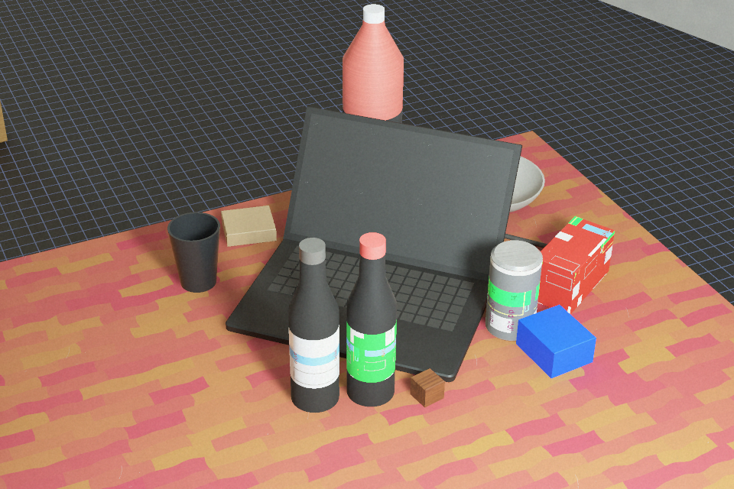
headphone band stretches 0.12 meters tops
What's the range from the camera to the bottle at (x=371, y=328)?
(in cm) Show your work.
True size ≈ 5.9 cm
Edges: (346, 319), (396, 319)
Size in the image = 396 − 346 = 50 px
Focal length ≈ 1260 px
Depth = focal length × true size ÷ size in the image = 1260 × 5.9 ÷ 50 = 148.7 cm
